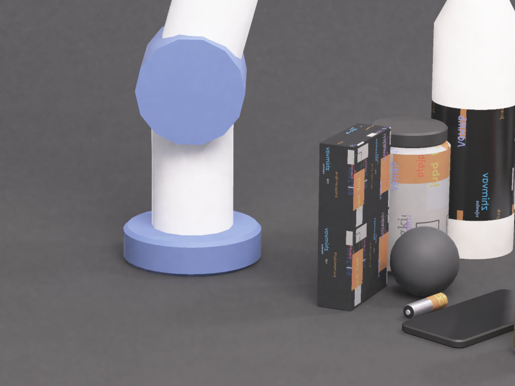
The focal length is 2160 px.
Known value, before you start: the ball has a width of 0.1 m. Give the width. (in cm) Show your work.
True size = 10.0 cm (as stated)
Answer: 10.0 cm
